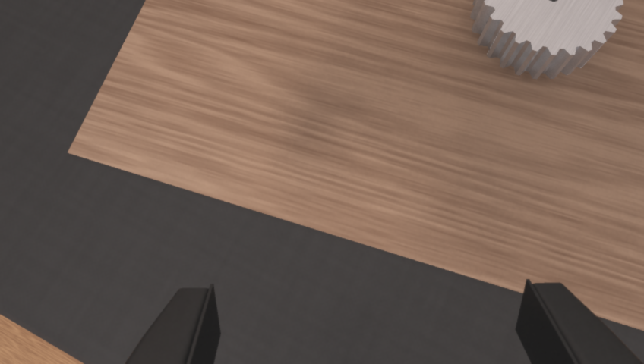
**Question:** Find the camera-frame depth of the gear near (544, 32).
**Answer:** about 18.7 centimetres

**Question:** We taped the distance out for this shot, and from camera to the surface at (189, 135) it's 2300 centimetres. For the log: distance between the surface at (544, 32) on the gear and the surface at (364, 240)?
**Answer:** about 10.3 centimetres

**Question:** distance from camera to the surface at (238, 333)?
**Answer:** about 17 centimetres

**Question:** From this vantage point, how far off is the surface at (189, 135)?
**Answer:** 2300 centimetres can't be right. It looks like about 19.3 centimetres.

